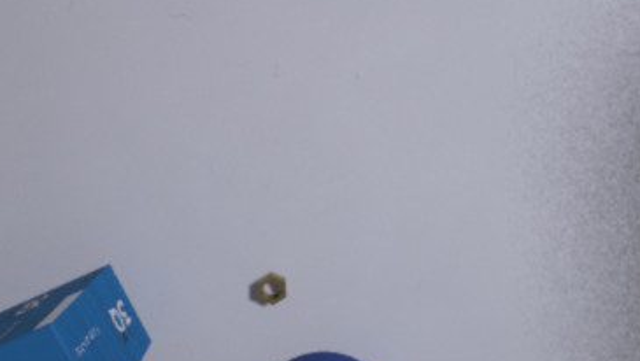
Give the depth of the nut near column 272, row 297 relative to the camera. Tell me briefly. 0.292 m from the camera.
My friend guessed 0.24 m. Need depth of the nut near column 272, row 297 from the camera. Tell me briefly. Estimated at 0.292 m.
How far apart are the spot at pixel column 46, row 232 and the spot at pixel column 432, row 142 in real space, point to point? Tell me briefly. roughly 0.184 m
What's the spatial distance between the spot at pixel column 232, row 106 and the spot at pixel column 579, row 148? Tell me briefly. I'd say 0.161 m.
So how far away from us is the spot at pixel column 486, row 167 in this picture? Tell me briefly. Estimated at 0.29 m.
